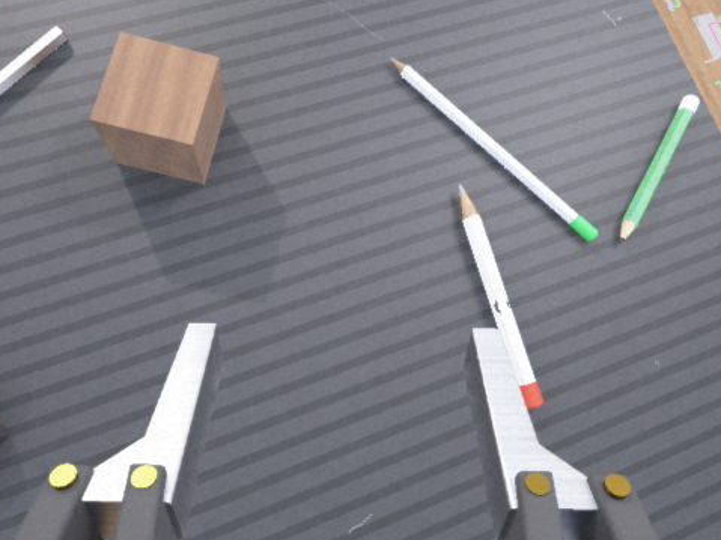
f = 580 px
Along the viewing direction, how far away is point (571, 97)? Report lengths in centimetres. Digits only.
34.1
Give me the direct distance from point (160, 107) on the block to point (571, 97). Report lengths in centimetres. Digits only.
23
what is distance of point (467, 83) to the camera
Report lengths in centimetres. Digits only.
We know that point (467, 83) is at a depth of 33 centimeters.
33
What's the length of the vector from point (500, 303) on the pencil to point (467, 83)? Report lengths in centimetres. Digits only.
12.8
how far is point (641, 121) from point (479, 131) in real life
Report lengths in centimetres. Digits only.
10.3
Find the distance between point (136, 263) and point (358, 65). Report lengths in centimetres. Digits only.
16
